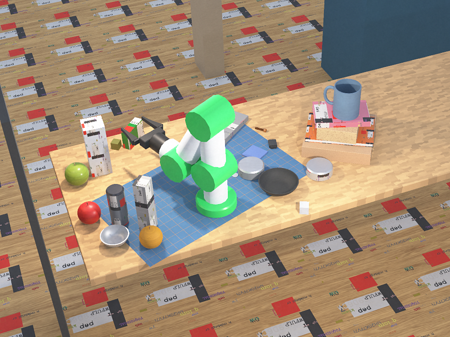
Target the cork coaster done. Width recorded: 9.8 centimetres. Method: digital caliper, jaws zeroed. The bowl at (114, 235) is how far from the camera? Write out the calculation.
True size ≈ 8.3 cm
Opposite edges: (100, 235), (128, 235)
Size in the image = 128 - 100 = 28 px
Focal length ≈ 750 px
Distance from the camera = focal length × true size / size in the image = 750 × 8.3 / 28 = 222.3 cm
